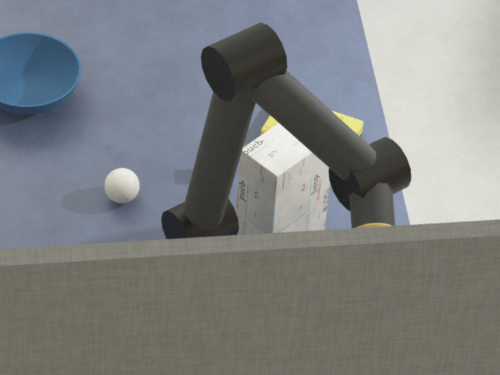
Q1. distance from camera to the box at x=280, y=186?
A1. Approximately 262 centimeters.

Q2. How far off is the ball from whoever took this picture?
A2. Maybe 276 centimeters.

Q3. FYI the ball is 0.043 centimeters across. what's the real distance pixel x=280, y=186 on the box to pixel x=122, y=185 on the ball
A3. roughly 23 centimeters

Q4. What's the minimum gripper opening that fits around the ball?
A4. It looks closer to 4 centimeters, so I'd double-check that 0.043 centimeters.

